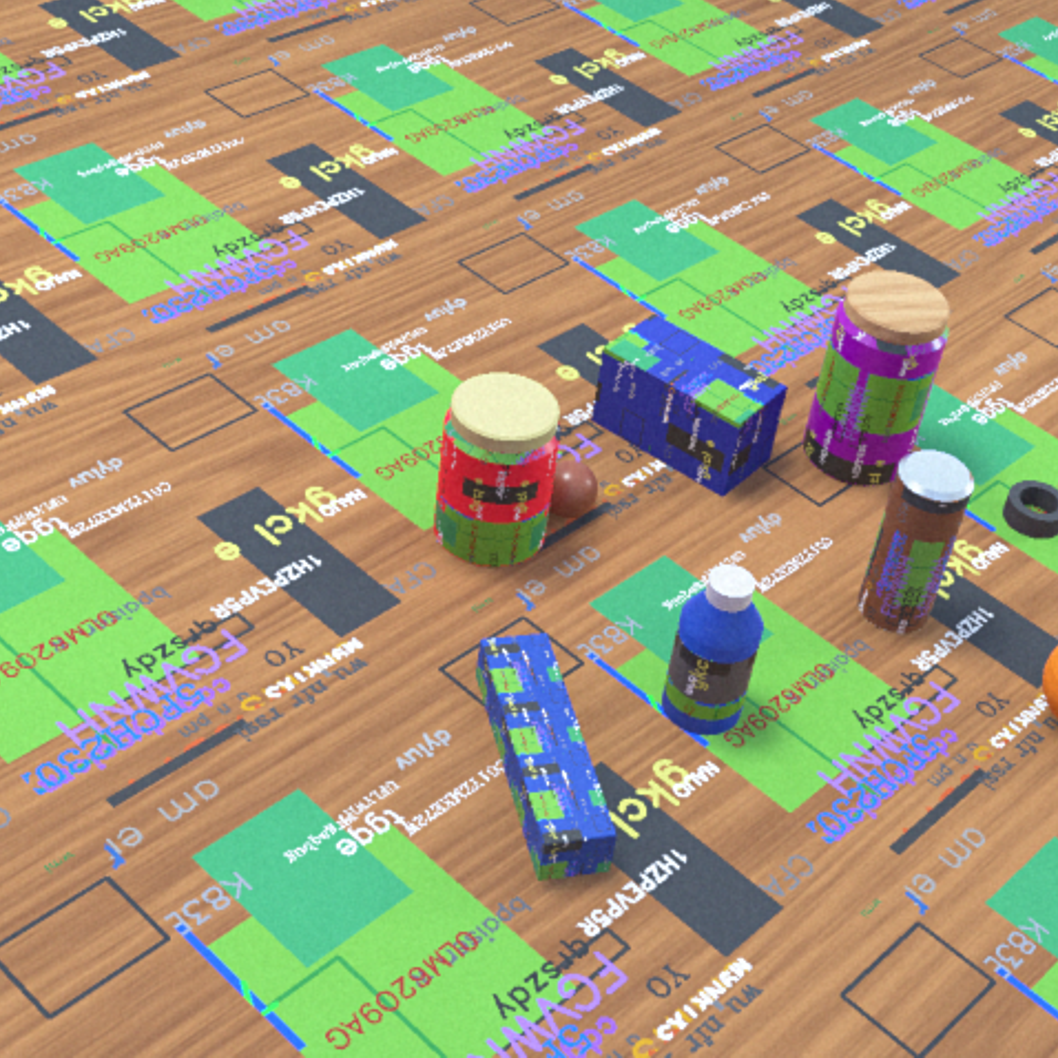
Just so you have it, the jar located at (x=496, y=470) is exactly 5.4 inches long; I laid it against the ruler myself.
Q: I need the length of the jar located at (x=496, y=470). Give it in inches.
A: Along its longest axis, the jar located at (x=496, y=470) measures 5.4 inches.
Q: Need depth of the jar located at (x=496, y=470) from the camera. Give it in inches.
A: The camera is separated from the jar located at (x=496, y=470) by 51.5 inches.
